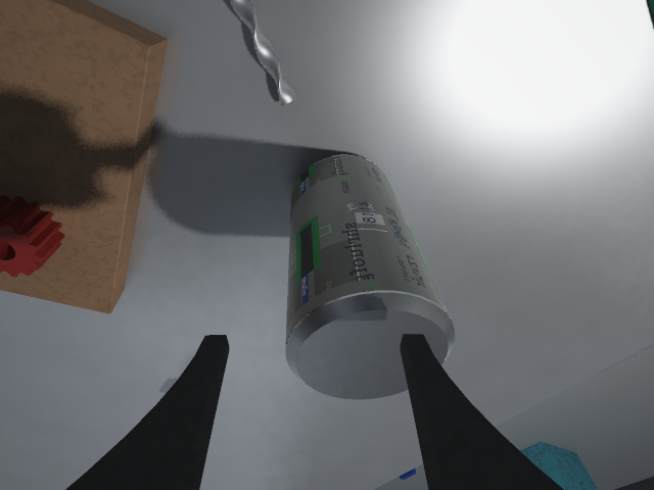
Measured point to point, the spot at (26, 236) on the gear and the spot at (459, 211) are 0.255 m apart.
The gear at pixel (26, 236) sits 0.171 m from the camera.
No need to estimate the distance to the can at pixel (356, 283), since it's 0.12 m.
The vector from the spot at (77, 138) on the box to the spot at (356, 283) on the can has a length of 0.16 m.
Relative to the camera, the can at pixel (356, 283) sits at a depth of 0.12 m.
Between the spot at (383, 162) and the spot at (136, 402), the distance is 0.371 m.
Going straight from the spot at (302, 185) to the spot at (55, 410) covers 0.399 m.
